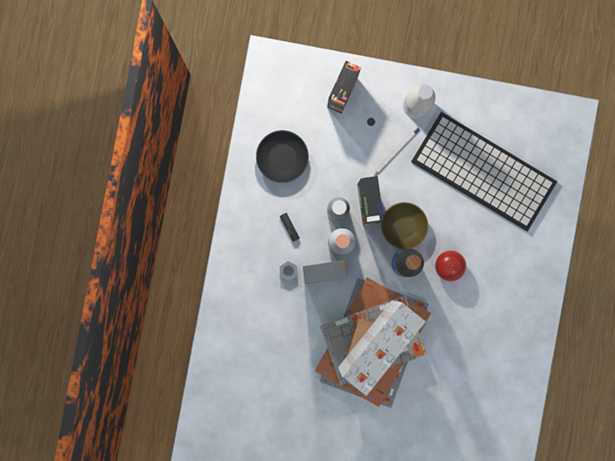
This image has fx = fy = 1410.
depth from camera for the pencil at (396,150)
3.13 metres
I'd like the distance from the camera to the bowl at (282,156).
3.13 metres
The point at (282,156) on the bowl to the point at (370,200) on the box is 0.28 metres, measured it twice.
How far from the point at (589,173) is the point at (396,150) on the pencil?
1.12 metres
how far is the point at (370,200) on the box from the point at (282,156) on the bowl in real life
0.28 metres
